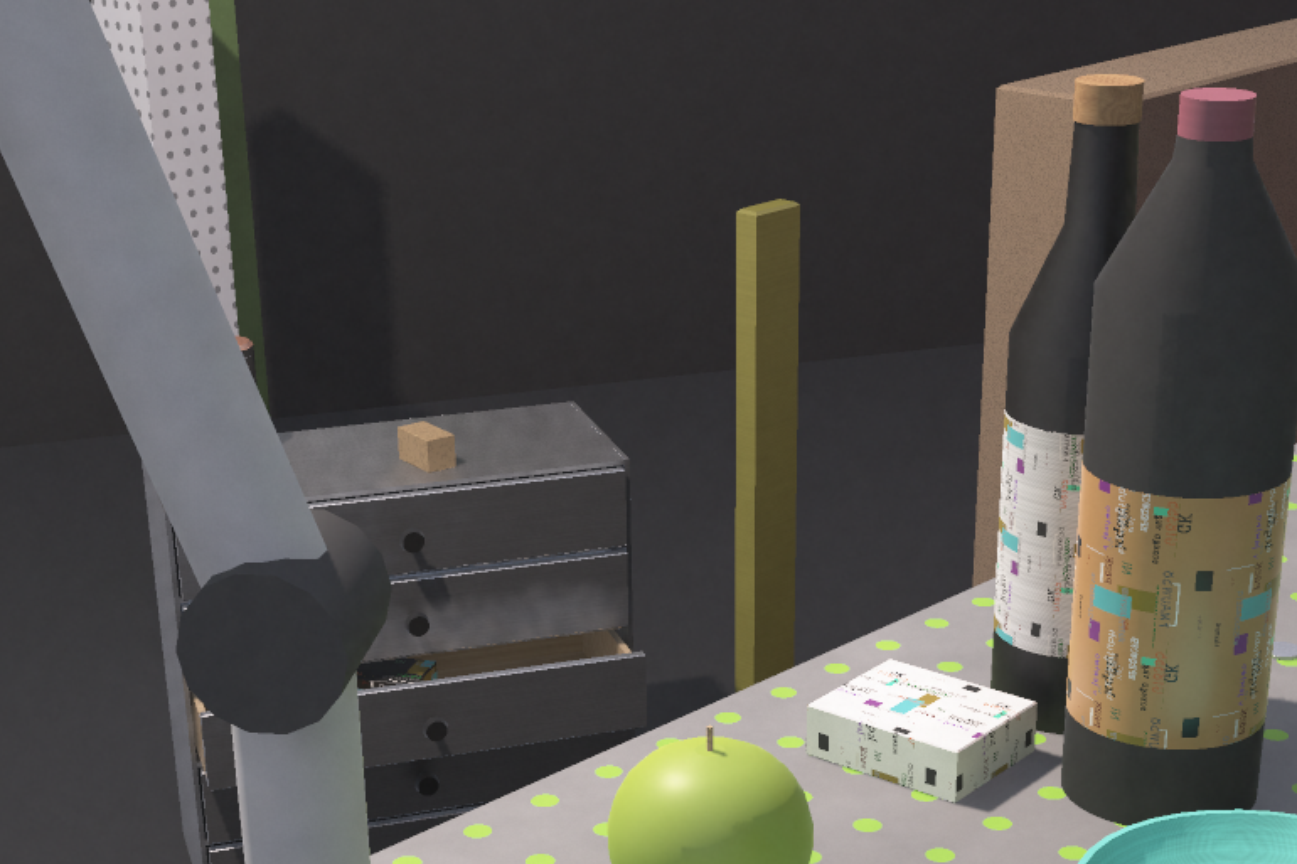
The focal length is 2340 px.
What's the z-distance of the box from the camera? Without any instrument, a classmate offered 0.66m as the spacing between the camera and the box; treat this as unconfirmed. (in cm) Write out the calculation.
Real size ≈ 9.8 cm
Edge pixels: (818, 700), (1020, 759)
Size in pixels = √((1020 − 818)² + (759 − 700)²) = 210 px
Distance = focal length × real size ÷ size in pixels = 2340 × 9.8 ÷ 210 = 109.2 cm
